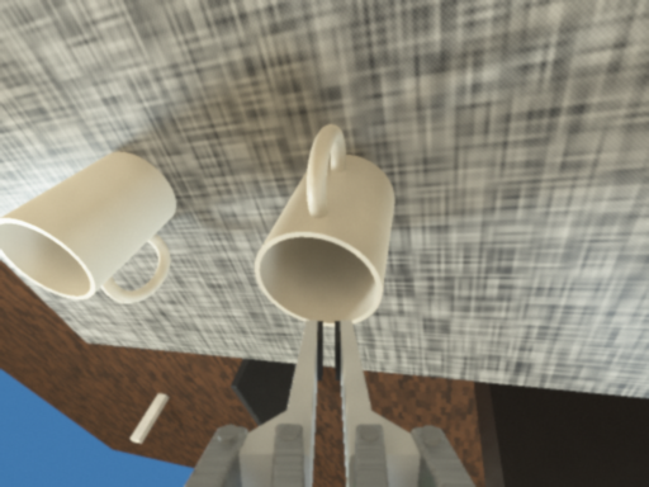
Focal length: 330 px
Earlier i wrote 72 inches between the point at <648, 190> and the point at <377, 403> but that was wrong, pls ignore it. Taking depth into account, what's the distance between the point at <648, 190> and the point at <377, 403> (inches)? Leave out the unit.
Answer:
89
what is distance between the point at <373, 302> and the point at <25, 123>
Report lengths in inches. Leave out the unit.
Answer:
13
